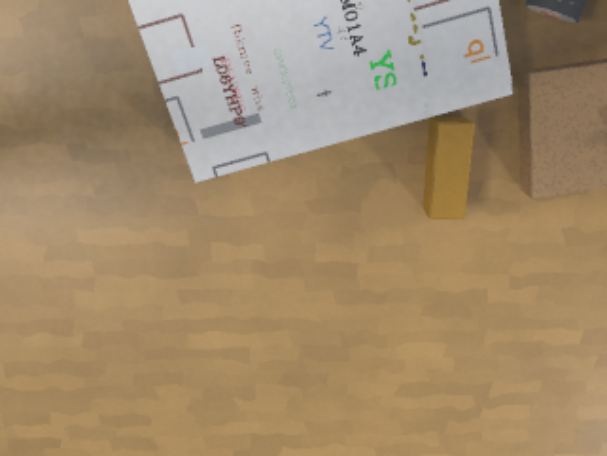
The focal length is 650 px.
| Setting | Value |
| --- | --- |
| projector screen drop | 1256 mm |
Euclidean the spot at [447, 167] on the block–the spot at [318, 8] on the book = 115 mm.
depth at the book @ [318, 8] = 377 mm.
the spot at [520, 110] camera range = 411 mm.
